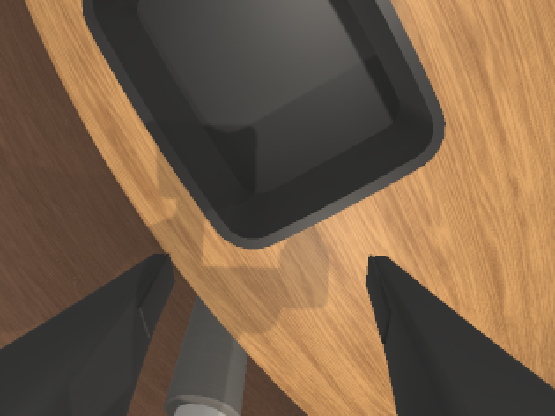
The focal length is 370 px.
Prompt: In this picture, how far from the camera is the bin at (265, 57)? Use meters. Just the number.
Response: 0.231

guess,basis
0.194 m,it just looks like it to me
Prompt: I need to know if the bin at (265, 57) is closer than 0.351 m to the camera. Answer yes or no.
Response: Yes.

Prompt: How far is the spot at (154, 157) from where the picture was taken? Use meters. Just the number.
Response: 0.269

